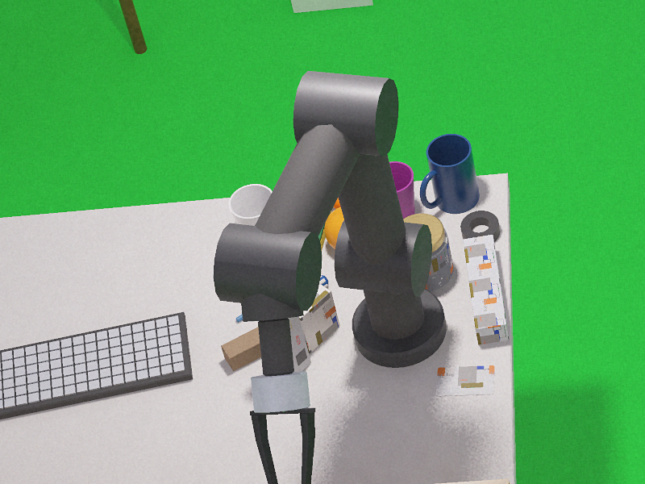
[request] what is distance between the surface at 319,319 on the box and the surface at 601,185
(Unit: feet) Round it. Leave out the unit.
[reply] 4
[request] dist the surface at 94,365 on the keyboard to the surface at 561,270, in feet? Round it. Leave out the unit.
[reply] 4
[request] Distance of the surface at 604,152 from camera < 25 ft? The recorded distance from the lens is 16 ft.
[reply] yep
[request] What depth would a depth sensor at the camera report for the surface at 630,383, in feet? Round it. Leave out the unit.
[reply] 15
